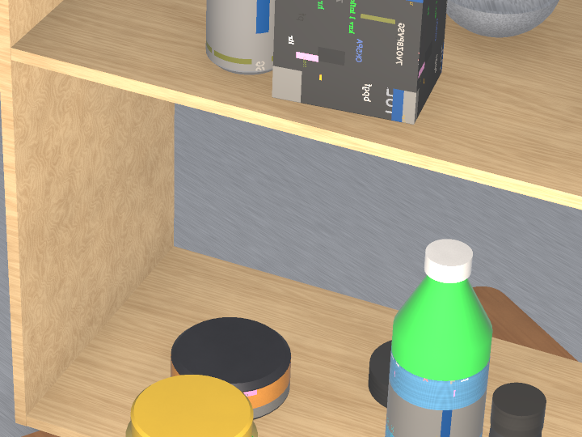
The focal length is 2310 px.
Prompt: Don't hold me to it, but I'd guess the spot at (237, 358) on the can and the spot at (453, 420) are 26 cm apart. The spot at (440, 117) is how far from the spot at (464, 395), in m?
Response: 0.2

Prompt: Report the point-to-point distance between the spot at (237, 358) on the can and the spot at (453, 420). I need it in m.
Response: 0.19

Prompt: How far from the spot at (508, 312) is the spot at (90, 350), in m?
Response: 0.32

